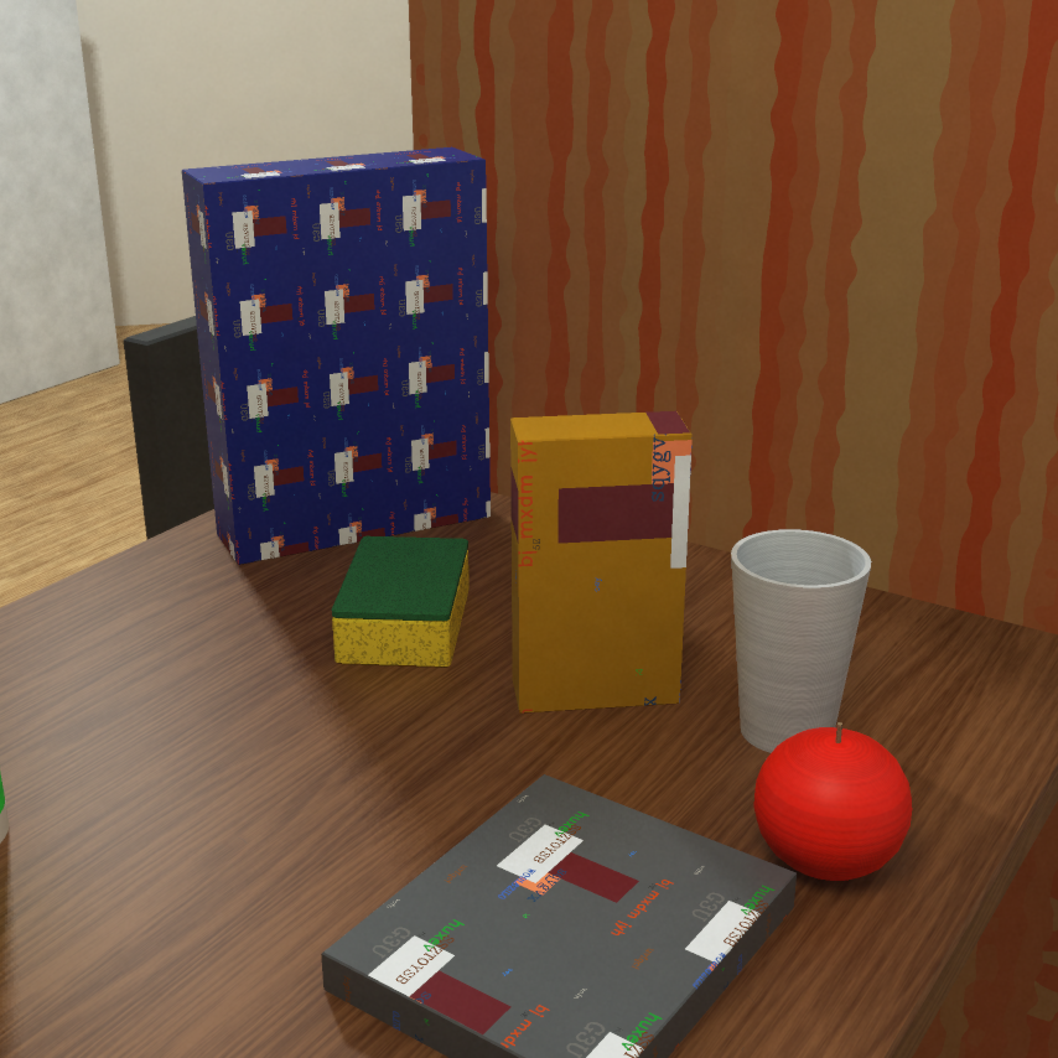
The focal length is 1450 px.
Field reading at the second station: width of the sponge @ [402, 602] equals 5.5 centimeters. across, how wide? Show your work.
True size: about 5.5 cm (from the question)
No estimate is needed, so the answer is 5.5 cm.
